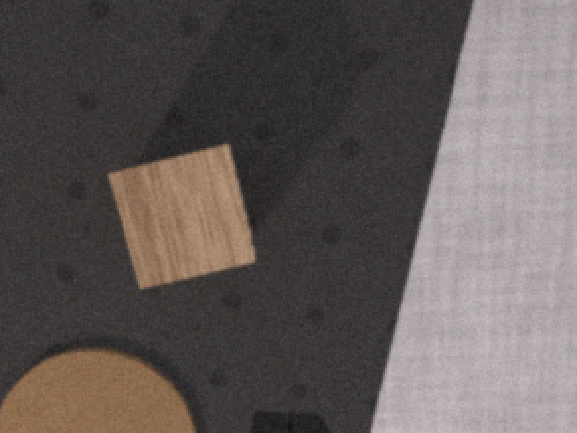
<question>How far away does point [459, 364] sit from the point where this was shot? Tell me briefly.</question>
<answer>That's 23.1 cm.</answer>
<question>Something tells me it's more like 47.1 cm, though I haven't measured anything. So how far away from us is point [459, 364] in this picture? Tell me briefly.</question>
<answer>Around 23.1 cm.</answer>
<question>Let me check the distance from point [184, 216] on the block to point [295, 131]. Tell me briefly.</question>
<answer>I'd say 6.7 cm.</answer>
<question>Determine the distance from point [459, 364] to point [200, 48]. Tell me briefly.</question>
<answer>approx 18.3 cm</answer>
